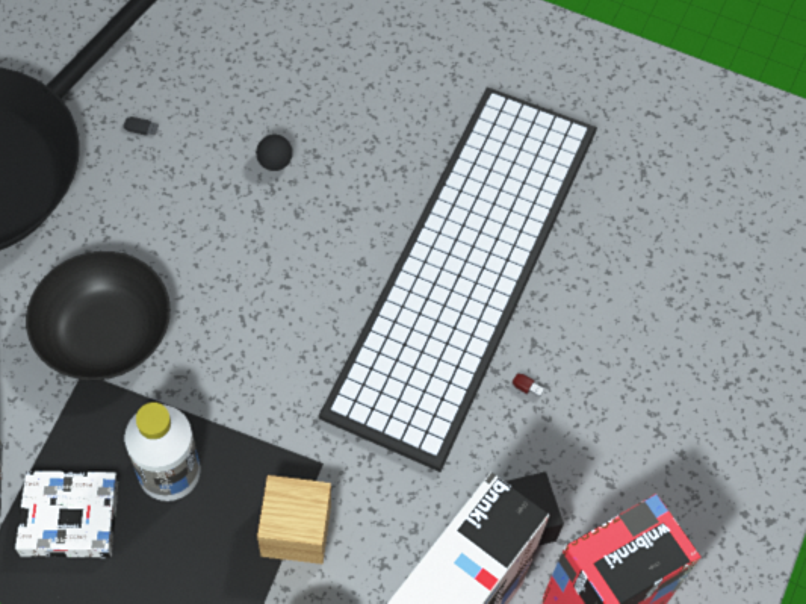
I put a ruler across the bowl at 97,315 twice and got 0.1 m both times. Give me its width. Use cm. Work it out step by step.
True size ≈ 10.0 cm (given)
No estimate is needed, so the answer is 10.0 cm.
